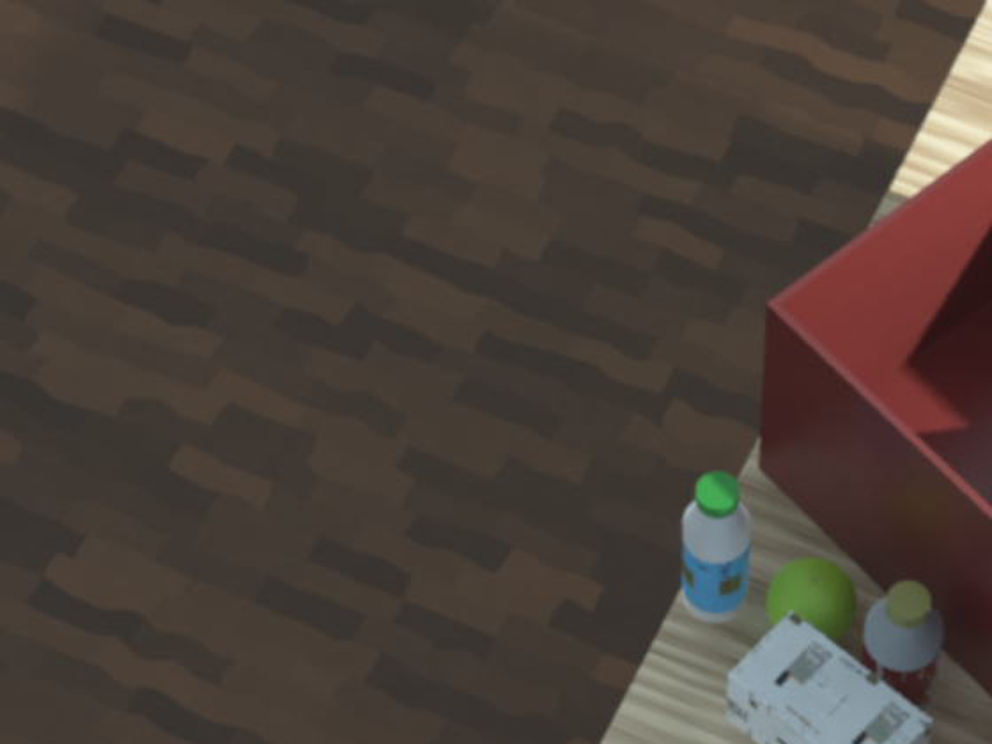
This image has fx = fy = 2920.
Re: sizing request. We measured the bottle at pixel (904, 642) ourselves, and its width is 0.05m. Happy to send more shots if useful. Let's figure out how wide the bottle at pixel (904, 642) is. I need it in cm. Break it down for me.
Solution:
Real size ≈ 5.0 cm, as given
So the width is 5.0 cm.
